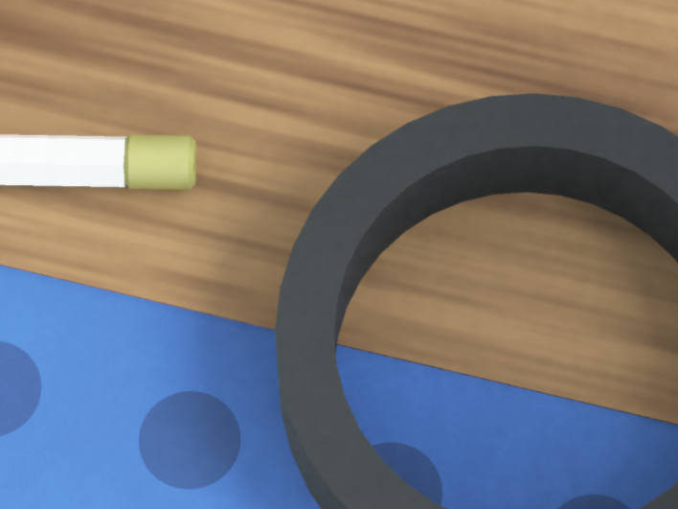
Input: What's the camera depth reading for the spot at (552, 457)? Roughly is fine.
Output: 50 cm
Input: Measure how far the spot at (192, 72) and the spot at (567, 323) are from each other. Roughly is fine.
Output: 9 cm
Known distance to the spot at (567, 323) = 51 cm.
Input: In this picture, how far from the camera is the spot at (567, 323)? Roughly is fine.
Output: 51 cm
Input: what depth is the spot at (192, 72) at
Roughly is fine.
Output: 53 cm
